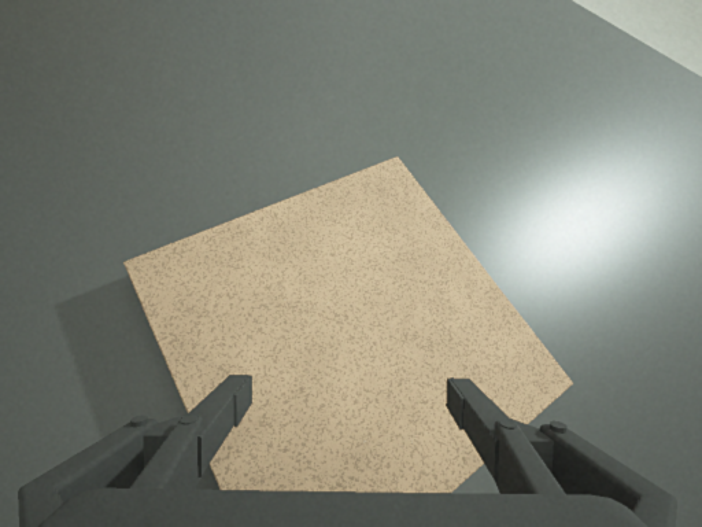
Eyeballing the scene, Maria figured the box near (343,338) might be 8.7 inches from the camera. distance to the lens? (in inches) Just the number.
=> 9.2
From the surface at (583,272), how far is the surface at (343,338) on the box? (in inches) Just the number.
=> 9.6
